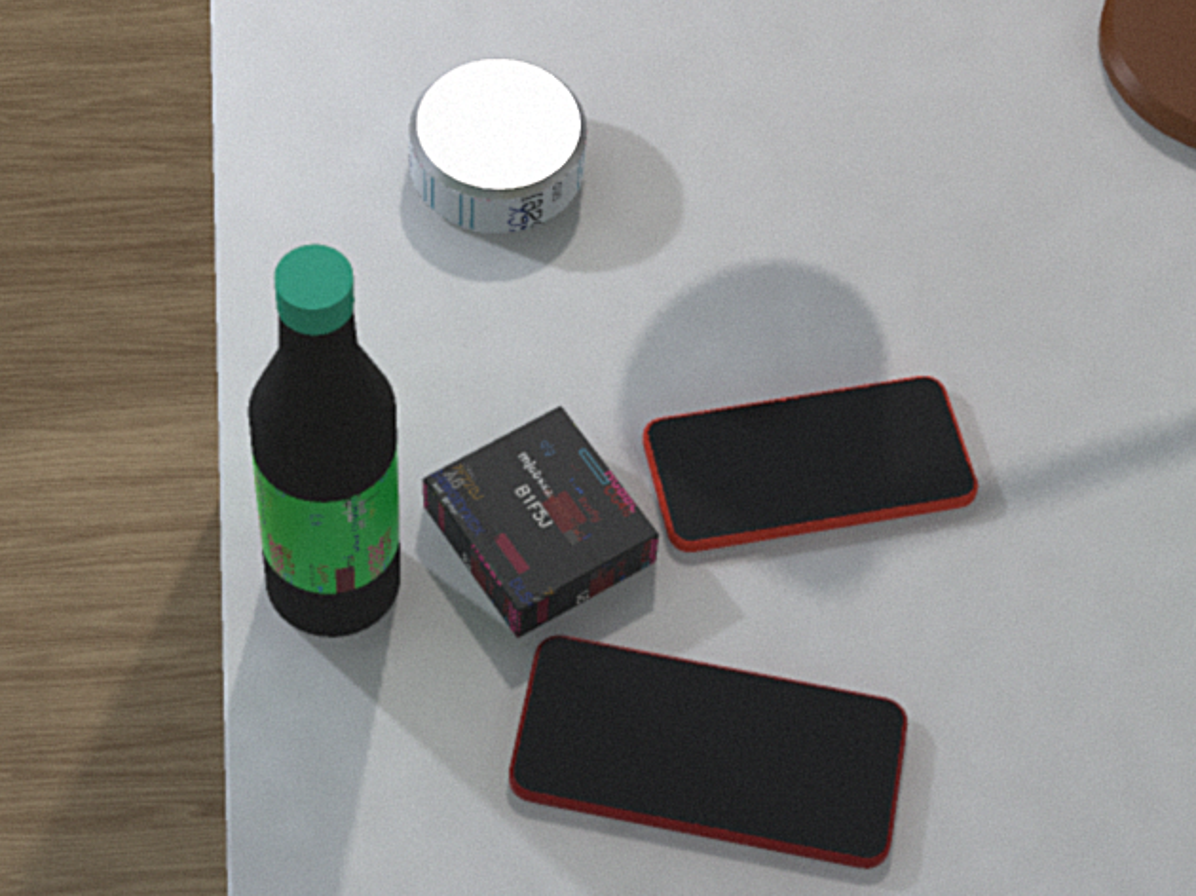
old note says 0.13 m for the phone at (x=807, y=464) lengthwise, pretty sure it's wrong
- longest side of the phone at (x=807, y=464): 0.14 m
